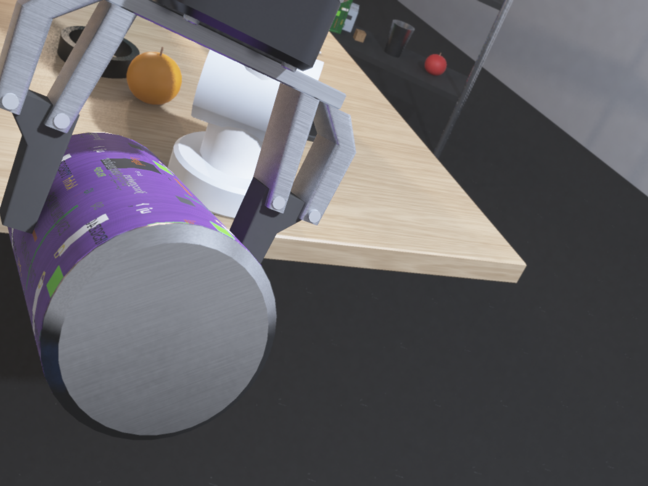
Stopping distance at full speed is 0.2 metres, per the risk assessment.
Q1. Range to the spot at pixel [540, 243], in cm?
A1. 258.4cm

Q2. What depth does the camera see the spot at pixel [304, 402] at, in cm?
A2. 156.1cm

